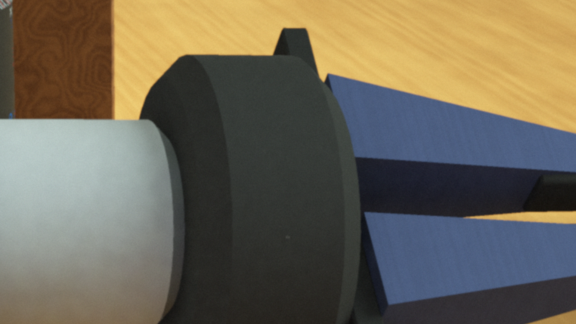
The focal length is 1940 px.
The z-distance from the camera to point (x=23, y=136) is 14.4 inches.
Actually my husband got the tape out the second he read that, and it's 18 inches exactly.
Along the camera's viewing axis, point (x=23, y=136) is 18 inches out.
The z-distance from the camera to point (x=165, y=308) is 18.4 inches.
